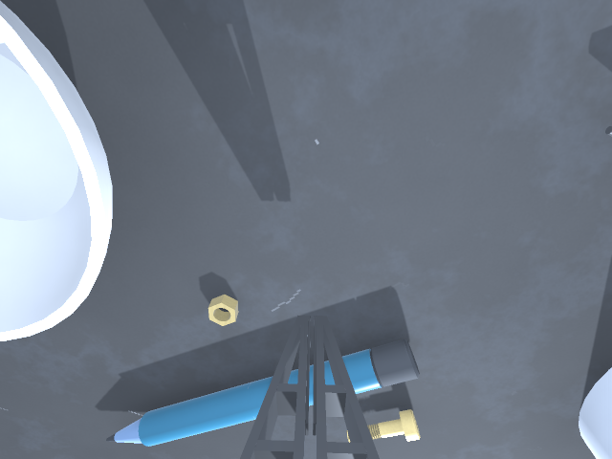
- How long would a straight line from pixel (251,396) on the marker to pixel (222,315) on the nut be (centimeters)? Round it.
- roughly 4 cm
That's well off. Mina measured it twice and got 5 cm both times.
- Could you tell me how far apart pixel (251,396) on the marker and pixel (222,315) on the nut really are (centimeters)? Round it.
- 5 cm
